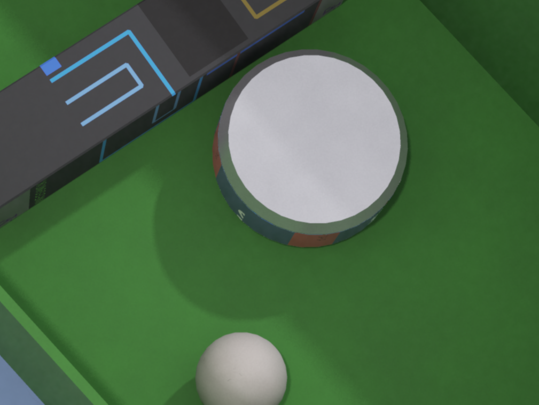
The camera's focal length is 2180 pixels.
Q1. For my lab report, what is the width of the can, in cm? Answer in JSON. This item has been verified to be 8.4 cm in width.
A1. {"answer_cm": 8.4}

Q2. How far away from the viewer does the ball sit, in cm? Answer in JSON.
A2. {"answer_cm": 92.9}

